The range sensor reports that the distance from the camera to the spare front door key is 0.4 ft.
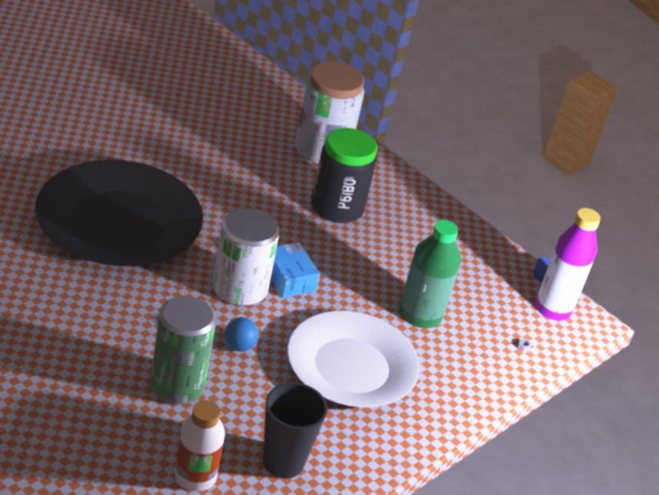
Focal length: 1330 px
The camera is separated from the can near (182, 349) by 5 ft.
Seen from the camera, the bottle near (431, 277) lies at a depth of 5.6 ft.
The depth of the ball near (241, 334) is 5.4 ft.
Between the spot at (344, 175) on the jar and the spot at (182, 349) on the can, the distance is 1.4 ft.
